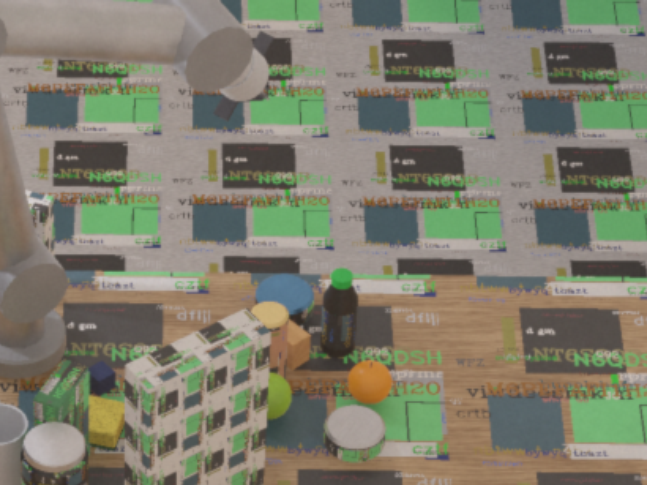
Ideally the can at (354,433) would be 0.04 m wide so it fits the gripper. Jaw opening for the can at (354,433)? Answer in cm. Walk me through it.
Distance from the camera ≈ 467.2 cm
Endpoints: (324, 434), (384, 434)
Apparent span = 384 − 324 = 60 px
Focal length ≈ 3380 px
Actual span = distance from the camera × apparent span ÷ focal length = 467.2 × 60 ÷ 3380 = 8.3 cm
